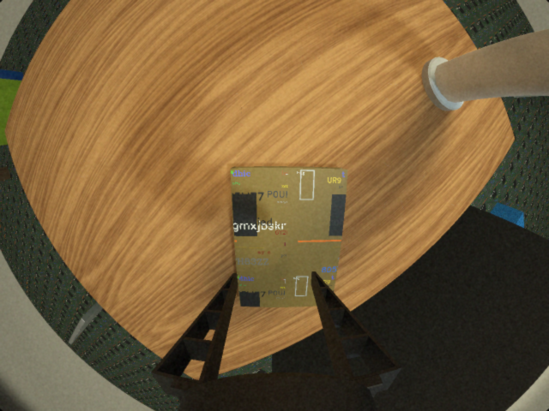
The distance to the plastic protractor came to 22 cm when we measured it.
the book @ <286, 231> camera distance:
27 cm
